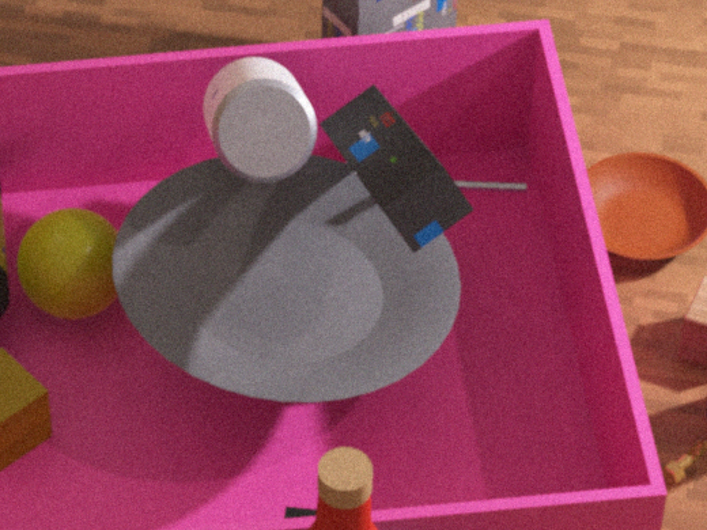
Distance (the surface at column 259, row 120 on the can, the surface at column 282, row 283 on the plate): 0.12 metres
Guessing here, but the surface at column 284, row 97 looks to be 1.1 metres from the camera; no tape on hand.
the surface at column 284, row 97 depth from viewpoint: 1.87 metres
